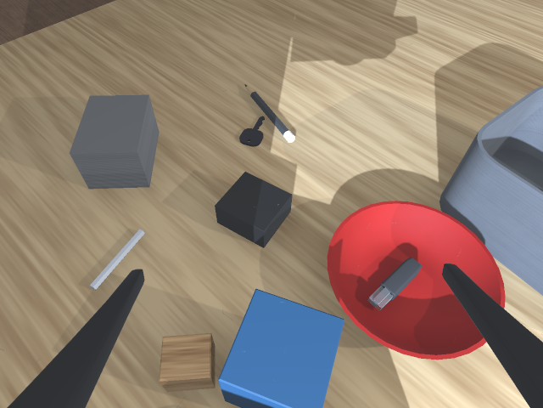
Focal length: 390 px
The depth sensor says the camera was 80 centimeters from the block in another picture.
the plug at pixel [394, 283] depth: 30 centimeters
